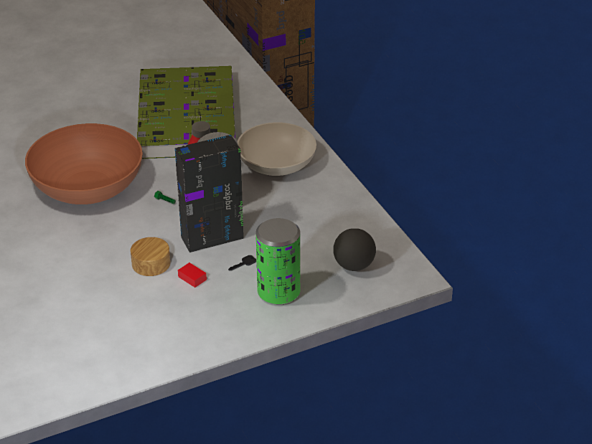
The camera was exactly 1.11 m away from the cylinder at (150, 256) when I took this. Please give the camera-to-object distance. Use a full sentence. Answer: The cylinder at (150, 256) is at a depth of 1.11 m.
